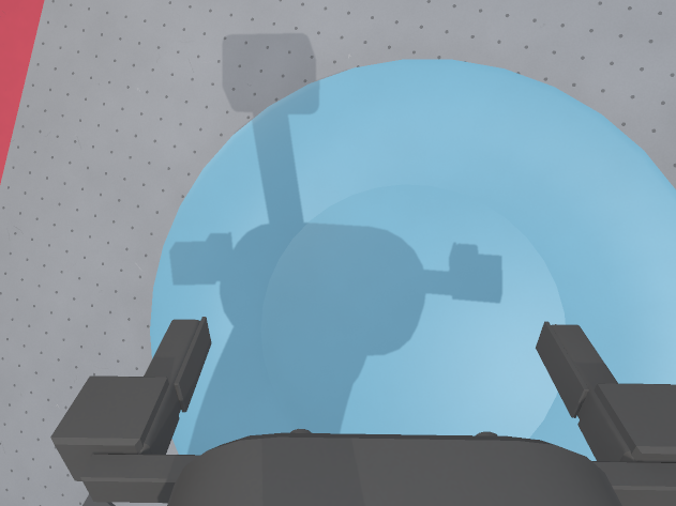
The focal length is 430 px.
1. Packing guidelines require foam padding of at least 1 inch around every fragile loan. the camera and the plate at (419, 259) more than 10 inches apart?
No
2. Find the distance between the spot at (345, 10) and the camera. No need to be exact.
Roughly 9 inches
